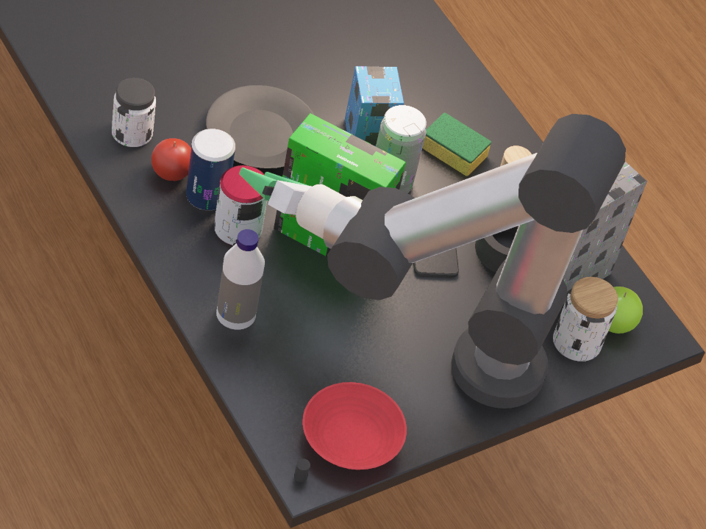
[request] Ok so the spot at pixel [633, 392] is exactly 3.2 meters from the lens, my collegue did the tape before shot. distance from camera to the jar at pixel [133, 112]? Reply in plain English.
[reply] The depth is 2.6 meters.
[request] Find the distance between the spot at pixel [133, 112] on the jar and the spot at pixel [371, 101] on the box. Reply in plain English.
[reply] 0.32 meters
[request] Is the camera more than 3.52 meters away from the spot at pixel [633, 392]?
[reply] No.
